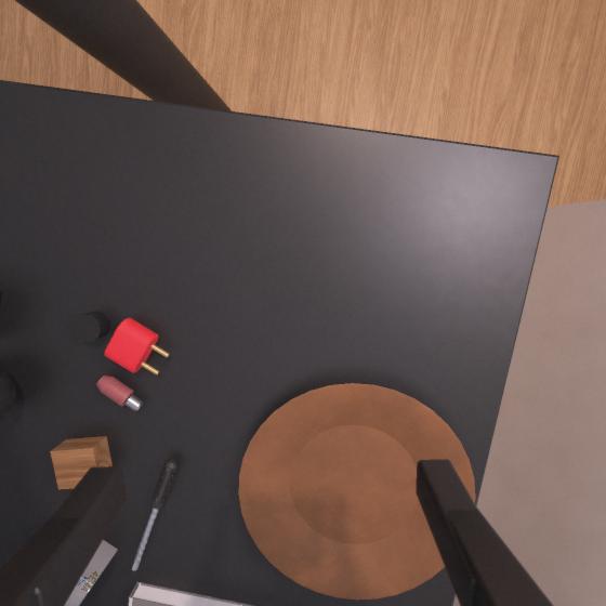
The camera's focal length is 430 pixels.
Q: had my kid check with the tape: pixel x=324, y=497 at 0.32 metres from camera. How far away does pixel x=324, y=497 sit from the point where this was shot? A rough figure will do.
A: 0.32 metres
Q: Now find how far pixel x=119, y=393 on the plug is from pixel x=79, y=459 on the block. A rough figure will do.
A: approximately 0.06 metres
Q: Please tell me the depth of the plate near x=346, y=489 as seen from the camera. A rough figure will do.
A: approximately 0.32 metres
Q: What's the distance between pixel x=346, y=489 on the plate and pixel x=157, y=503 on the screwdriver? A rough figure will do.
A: approximately 0.14 metres
